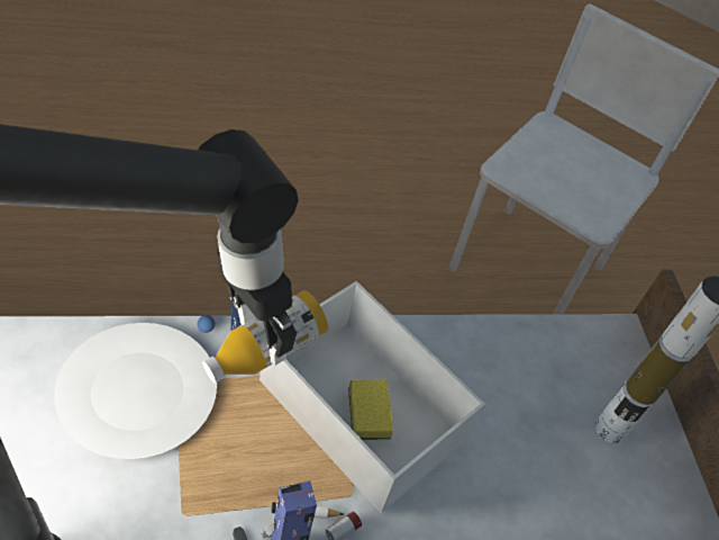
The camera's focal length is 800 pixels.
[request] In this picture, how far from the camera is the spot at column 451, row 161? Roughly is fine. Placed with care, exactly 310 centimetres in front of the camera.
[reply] 310 centimetres
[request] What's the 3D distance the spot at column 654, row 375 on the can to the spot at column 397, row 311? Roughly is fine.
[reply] 142 centimetres
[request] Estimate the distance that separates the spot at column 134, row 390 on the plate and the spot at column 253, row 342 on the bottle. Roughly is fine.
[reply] 41 centimetres
